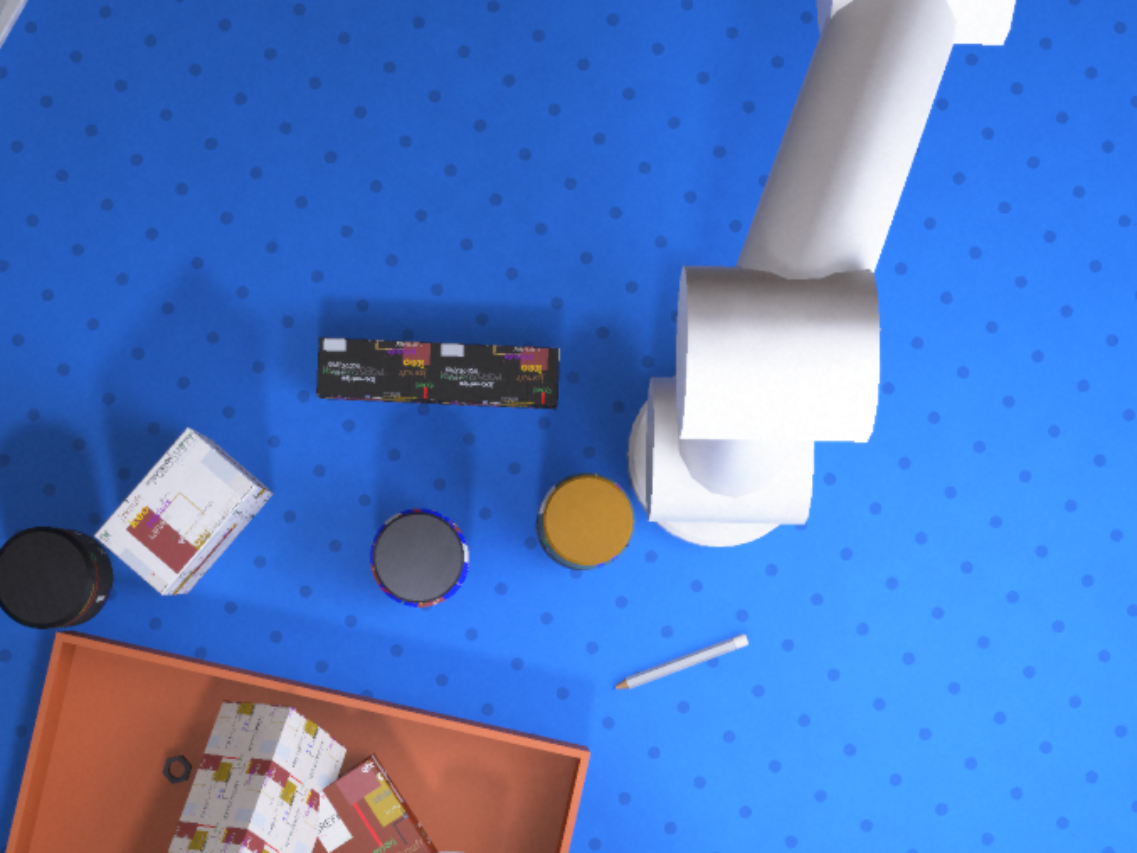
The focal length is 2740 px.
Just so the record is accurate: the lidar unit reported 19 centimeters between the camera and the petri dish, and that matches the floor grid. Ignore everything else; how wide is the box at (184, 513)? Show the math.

Distance from the camera ≈ 192.0 cm
Edges: (134, 571), (232, 457)
Size in the image = √((232 − 134)² + (571 − 457)²) = 150 px
True size = distance from the camera × size in the image / focal length = 192.0 × 150 / 2740 = 10.5 cm
